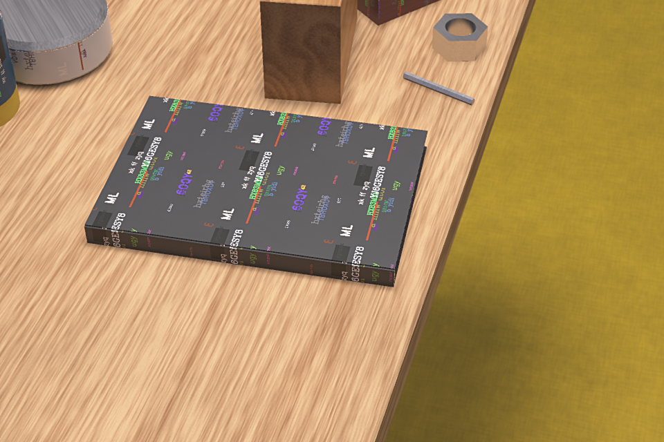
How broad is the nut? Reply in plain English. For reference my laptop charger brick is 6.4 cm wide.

The nut measures 3.6 cm across.

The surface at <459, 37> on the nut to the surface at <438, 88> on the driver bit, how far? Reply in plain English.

Between the surface at <459, 37> on the nut and the surface at <438, 88> on the driver bit, the distance is 4.3 cm.

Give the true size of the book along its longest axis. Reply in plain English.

The longest visible dimension of the book is 17.9 cm.

